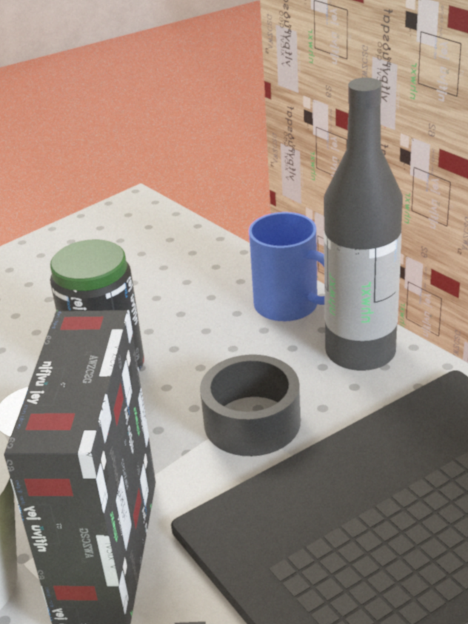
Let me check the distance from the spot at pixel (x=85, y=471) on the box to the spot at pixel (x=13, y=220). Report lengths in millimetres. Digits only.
2239
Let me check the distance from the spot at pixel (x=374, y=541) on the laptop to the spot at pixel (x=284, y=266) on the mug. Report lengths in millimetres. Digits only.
345
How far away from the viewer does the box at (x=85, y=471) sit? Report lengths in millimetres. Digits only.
671
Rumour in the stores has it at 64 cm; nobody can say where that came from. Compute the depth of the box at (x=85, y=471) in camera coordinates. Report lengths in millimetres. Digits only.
671
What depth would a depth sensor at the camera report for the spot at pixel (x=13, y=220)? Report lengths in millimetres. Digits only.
2815
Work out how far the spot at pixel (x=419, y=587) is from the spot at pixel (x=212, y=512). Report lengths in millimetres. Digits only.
191
